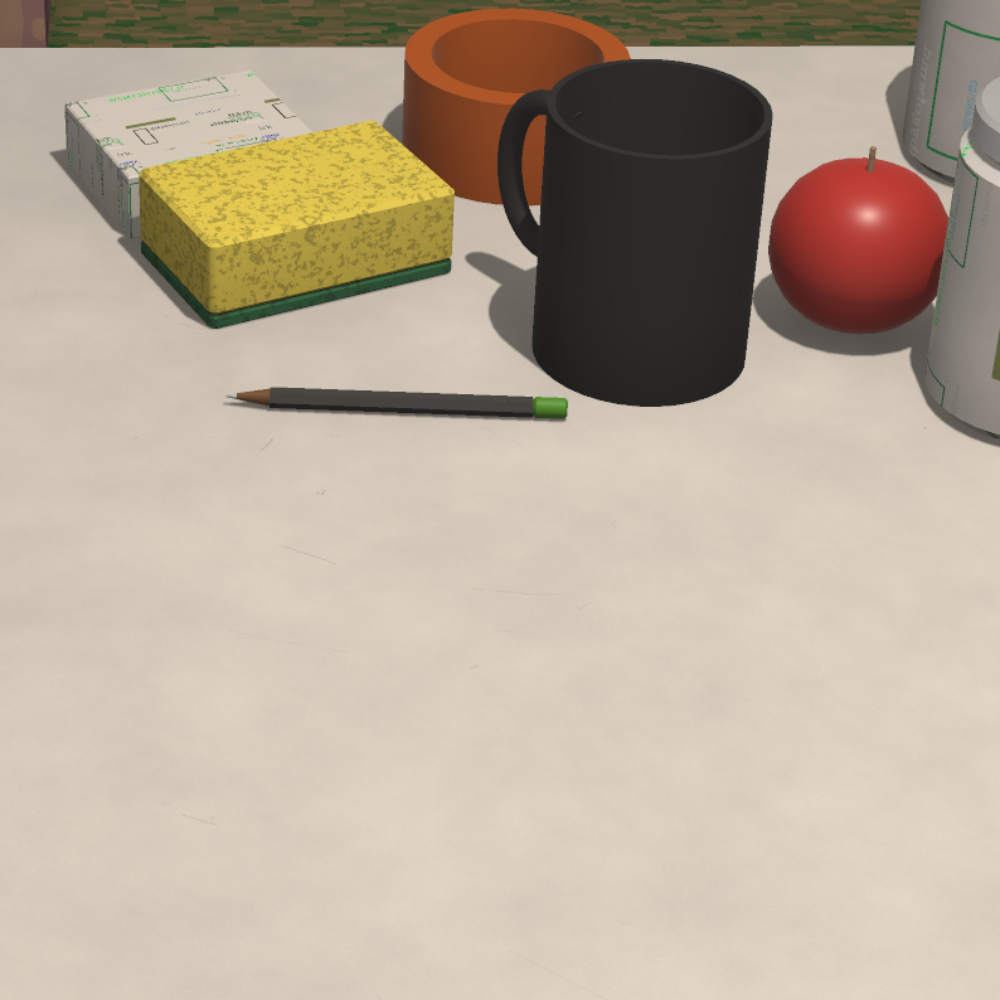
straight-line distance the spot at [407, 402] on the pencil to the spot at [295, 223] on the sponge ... 4 in
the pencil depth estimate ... 43 in
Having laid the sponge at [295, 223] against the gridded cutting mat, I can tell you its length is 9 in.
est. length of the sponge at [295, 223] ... 9 in
